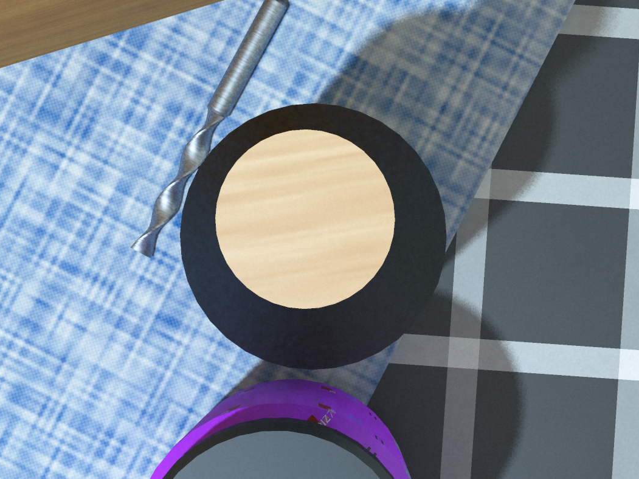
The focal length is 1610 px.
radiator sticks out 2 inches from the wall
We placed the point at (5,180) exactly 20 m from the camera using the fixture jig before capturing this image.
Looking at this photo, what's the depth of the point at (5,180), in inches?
20 m can't be right. It looks like about 20 inches.

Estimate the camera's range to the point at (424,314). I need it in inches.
About 20 inches.

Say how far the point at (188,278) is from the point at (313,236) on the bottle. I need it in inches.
About 4 inches.

